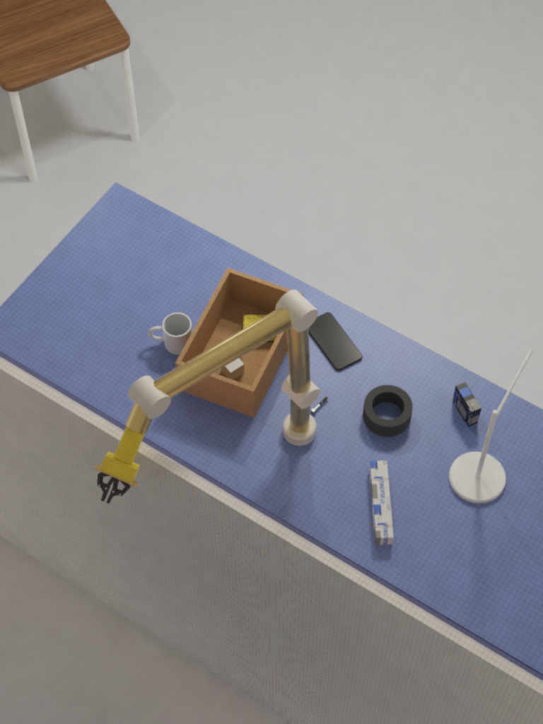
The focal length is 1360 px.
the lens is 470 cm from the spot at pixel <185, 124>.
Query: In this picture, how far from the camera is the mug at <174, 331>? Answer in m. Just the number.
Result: 3.34
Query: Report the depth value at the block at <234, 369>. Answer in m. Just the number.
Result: 3.24
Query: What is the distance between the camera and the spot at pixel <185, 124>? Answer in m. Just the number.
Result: 4.7
